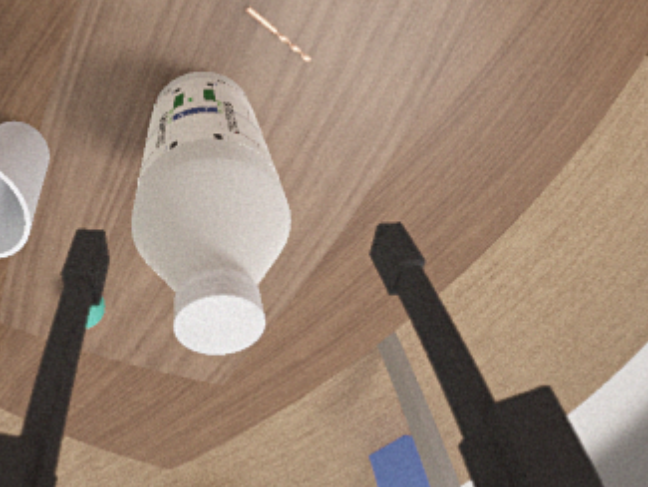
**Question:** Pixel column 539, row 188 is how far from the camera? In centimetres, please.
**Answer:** 41.4 centimetres or so.

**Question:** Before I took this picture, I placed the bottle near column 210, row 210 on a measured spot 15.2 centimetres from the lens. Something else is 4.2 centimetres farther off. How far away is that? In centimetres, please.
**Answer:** That would be 19.4 centimetres.

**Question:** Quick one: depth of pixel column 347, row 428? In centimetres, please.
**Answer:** The camera is 225.6 centimetres from pixel column 347, row 428.

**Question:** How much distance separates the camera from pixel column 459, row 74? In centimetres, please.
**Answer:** 31 centimetres.

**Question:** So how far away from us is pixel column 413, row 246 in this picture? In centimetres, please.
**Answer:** 11.6 centimetres from the camera.

